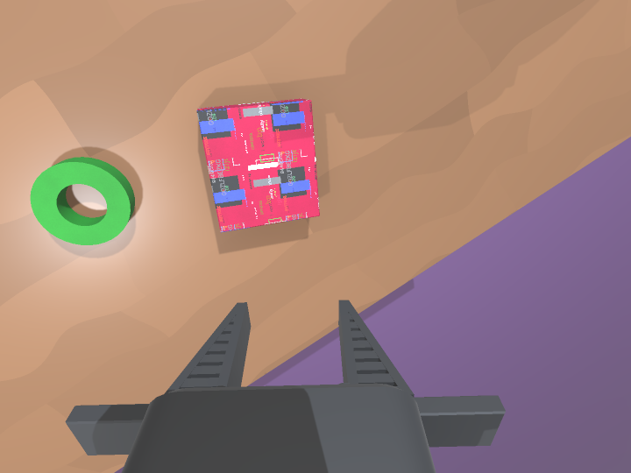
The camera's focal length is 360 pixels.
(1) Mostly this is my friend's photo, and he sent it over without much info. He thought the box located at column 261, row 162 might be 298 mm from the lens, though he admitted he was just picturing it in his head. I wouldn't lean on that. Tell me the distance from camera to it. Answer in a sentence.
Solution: Along the camera's viewing axis, the box located at column 261, row 162 is 269 mm out.
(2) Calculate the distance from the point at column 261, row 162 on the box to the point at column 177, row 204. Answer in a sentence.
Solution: The segment joining the point at column 261, row 162 on the box and the point at column 177, row 204 has a length of 84 mm.
